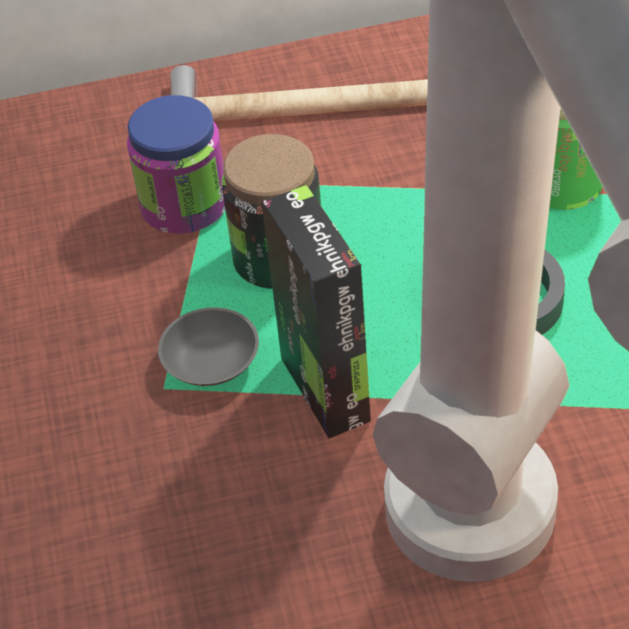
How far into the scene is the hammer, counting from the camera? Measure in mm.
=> About 1462 millimetres.
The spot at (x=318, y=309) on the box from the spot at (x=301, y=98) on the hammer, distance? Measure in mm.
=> About 416 millimetres, straight-line.
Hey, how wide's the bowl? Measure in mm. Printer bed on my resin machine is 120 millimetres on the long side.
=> Something like 83 millimetres.
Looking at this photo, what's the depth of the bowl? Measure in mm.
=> Around 1269 millimetres.
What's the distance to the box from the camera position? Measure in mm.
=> About 1092 millimetres.
